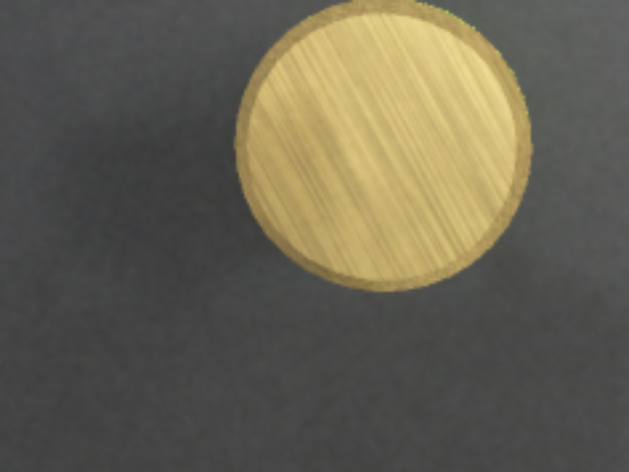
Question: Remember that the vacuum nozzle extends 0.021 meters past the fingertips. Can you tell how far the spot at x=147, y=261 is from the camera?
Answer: 0.351 meters

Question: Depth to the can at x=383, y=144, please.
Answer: 0.218 meters

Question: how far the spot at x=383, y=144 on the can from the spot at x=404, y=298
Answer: 0.131 meters

